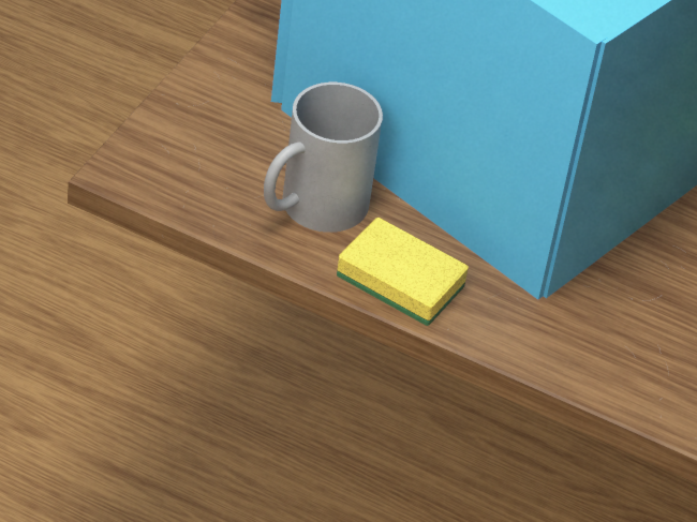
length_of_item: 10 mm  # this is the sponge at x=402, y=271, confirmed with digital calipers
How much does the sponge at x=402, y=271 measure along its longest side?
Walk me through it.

10 mm can't be right, so I'll go by the picture.
Distance from the camera: about 192.8 cm
Endpoints: (352, 243), (452, 298)
Apparent size = sqrt((452 - 352)^2 + (298 - 243)^2) = 114 px
Focal length: about 2290 px
Actual size = distance from the camera * apparent size / focal length = 192.8 * 114 / 2290 = 9.6 cm
